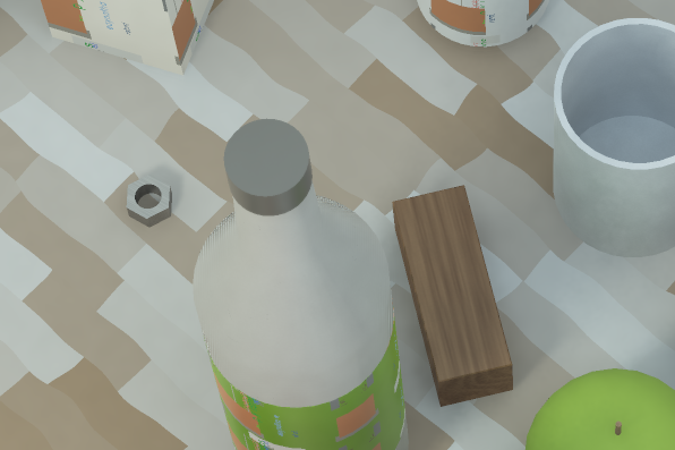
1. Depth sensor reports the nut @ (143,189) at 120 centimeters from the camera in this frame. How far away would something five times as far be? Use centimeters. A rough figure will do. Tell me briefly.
That would be 600 centimeters.
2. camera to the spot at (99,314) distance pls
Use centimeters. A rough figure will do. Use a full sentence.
Seen from the camera, the spot at (99,314) lies at a depth of 119 centimeters.
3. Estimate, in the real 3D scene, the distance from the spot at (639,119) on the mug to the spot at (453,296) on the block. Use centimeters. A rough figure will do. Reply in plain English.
Straight-line distance, the spot at (639,119) on the mug to the spot at (453,296) on the block: 11 centimeters.
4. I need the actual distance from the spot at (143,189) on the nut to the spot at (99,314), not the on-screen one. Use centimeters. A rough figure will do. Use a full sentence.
Taking depth into account, the spot at (143,189) on the nut and the spot at (99,314) are 5 centimeters apart.
